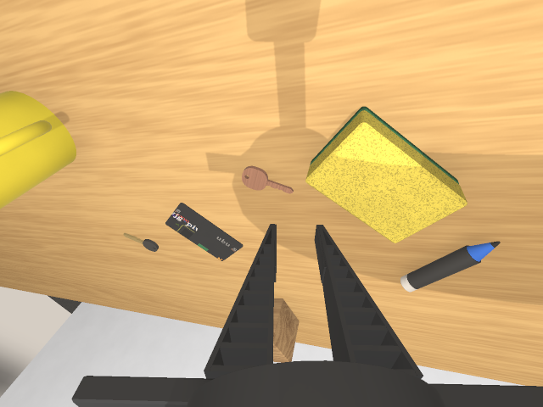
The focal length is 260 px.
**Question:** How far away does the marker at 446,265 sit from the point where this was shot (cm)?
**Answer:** 22.4 cm.

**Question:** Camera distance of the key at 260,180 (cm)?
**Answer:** The depth is 22.9 cm.

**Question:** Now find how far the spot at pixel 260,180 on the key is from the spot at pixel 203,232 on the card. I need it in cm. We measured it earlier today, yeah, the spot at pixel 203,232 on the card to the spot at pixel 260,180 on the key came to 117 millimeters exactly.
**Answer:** It comes to 11.7 cm.

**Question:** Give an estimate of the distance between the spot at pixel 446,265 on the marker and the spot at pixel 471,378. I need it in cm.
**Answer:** Straight line: 52.4 cm.

